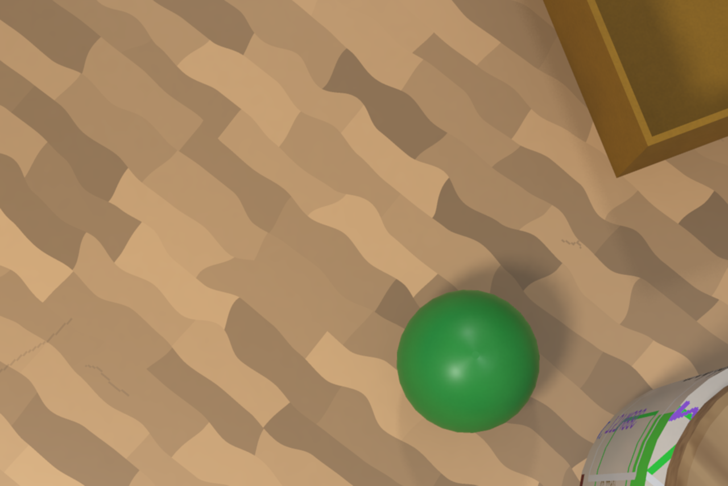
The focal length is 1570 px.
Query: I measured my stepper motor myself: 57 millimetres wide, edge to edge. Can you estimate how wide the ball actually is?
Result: 39 millimetres
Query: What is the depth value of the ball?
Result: 419 millimetres
